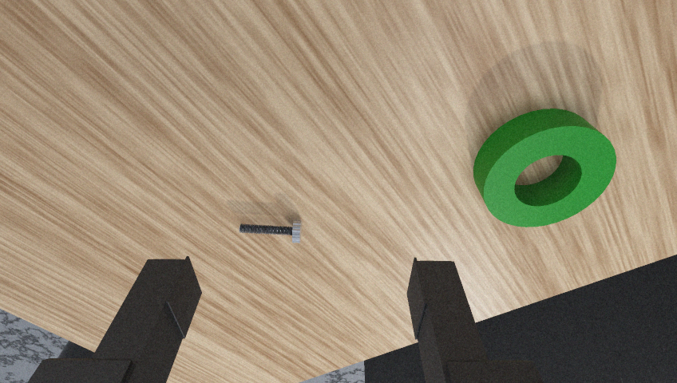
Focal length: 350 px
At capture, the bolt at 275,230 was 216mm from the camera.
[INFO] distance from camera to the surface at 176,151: 194mm.
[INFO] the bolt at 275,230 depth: 216mm.
